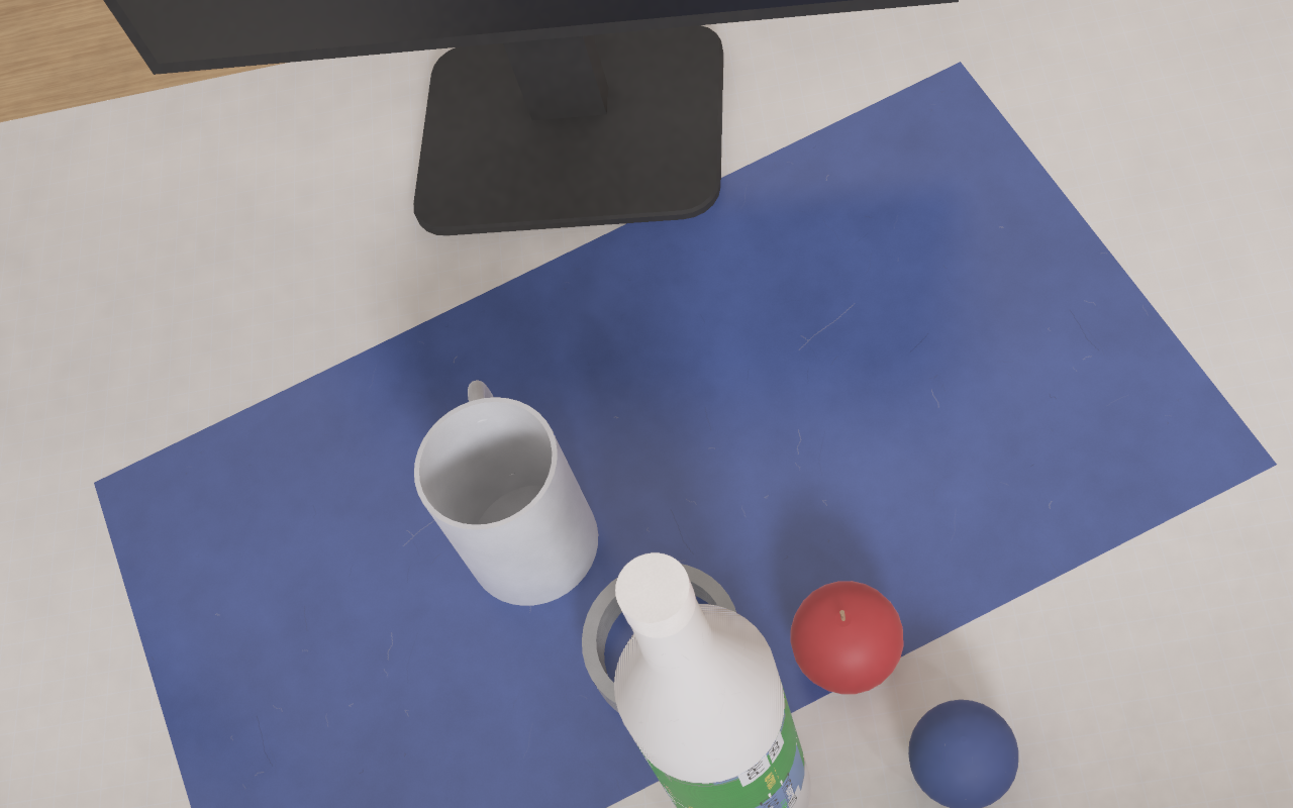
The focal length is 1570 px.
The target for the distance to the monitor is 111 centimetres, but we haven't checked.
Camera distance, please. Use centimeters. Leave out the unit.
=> 113.6
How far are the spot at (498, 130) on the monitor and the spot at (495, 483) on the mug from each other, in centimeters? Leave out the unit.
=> 29.1
